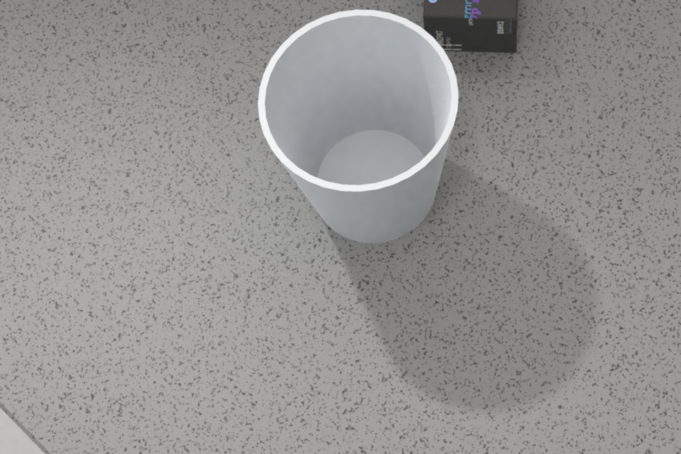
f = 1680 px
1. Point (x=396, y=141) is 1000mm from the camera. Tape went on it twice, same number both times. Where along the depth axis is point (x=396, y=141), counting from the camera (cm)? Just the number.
100
